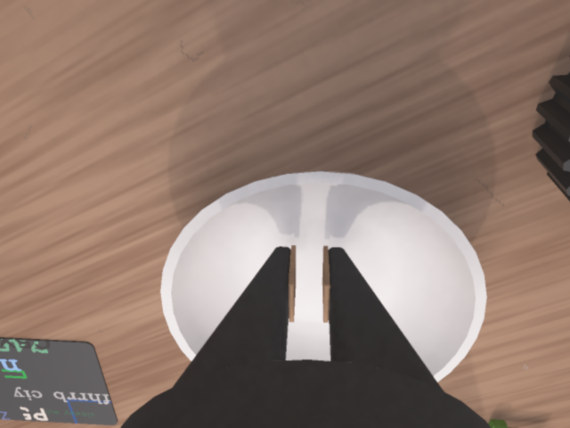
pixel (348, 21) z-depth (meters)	0.118
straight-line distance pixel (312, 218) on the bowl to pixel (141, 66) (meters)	0.065
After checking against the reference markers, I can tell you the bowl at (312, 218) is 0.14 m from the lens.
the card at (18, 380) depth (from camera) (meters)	0.198
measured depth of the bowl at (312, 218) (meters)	0.14
